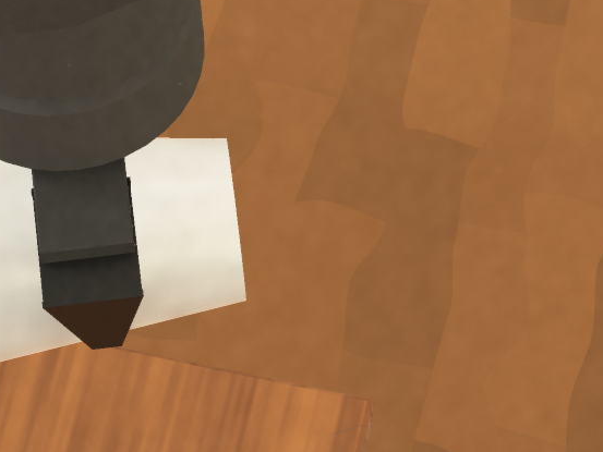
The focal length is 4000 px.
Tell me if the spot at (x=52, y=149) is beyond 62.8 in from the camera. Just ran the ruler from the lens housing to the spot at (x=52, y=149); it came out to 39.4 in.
no
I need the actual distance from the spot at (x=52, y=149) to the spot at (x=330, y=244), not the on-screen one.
~46.2 in
